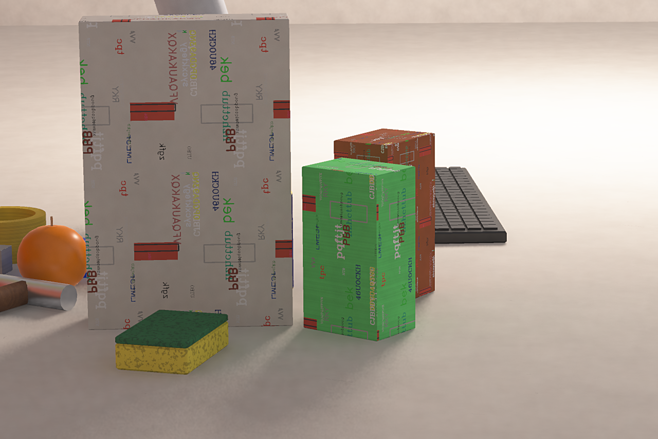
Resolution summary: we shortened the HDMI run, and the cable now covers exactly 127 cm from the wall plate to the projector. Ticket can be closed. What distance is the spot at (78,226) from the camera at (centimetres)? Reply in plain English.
The depth of the spot at (78,226) is 251 cm.
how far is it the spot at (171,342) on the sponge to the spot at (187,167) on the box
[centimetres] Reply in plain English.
The straight-line distance between the spot at (171,342) on the sponge and the spot at (187,167) on the box is 21 cm.
